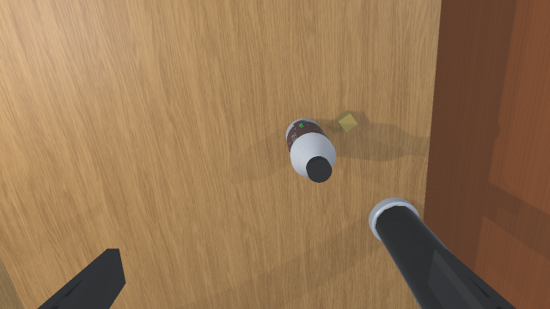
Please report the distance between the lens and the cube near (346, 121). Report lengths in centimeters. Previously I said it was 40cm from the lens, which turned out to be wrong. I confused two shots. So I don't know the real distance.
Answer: 48.4
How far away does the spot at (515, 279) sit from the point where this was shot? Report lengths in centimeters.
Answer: 73.7
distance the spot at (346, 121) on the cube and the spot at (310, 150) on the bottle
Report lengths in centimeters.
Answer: 13.5
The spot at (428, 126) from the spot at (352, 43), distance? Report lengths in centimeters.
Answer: 19.7
